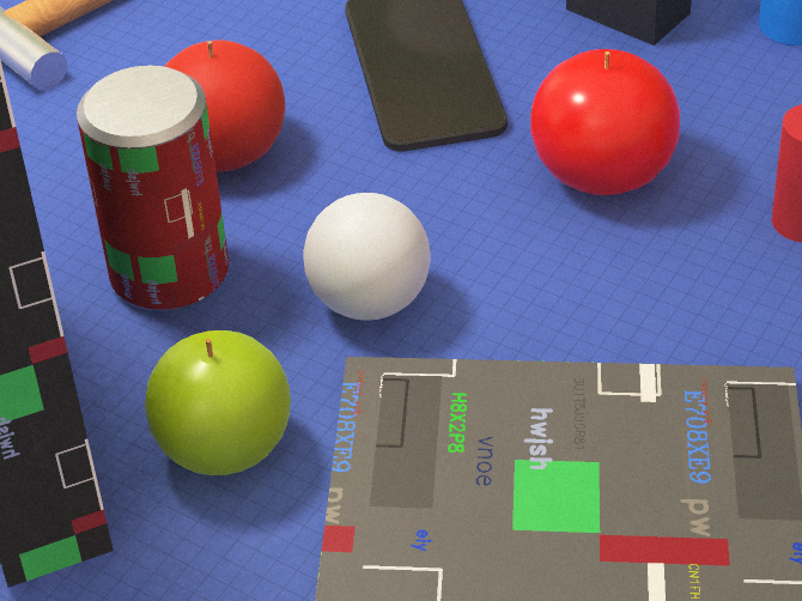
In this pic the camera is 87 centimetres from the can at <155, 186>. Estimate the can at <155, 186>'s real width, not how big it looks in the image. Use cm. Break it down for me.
Distance ≈ 87.0 cm (from the question)
Edge pixels: (93, 196), (216, 179)
Size in pixels = √((216 − 93)² + (196 − 179)²) = 124 px
Focal length ≈ 1830 px
True size = distance × size in pixels / focal length = 87.0 × 124 / 1830 = 5.9 cm
